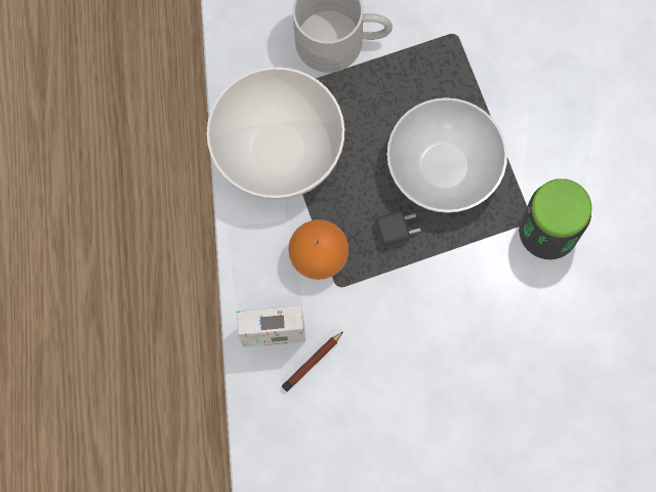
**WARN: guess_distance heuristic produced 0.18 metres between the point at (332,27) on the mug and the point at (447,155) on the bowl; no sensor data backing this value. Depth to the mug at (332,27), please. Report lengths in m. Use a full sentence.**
The camera is separated from the mug at (332,27) by 1.73 metres.

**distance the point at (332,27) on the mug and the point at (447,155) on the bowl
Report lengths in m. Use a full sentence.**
Between the point at (332,27) on the mug and the point at (447,155) on the bowl, the distance is 0.22 metres.

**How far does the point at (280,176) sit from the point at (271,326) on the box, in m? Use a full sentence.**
Between the point at (271,326) on the box and the point at (280,176), the distance is 0.22 metres.

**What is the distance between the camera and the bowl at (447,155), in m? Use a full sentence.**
Along the camera's viewing axis, the bowl at (447,155) is 1.68 metres out.

